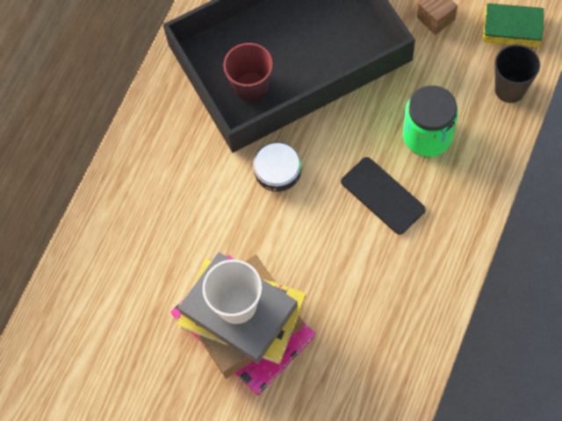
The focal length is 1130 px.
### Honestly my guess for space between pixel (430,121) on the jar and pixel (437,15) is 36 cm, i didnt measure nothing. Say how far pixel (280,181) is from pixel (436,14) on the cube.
43 cm

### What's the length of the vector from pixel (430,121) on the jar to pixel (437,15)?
26 cm

